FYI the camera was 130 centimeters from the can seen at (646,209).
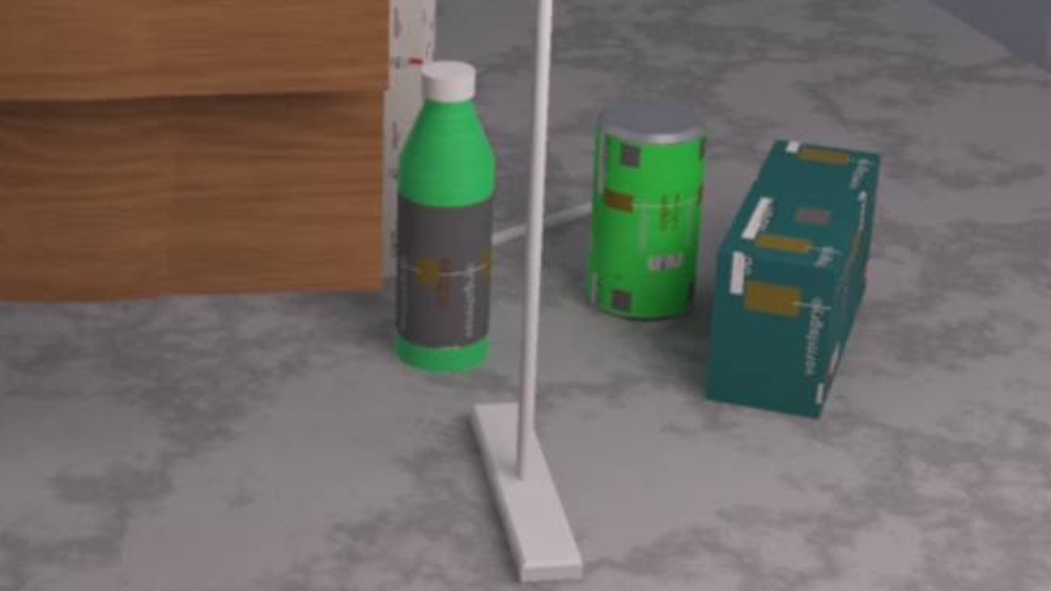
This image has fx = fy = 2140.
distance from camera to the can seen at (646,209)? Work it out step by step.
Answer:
Distance ≈ 130.0 cm (from the question)
So the depth is 130.0 cm.
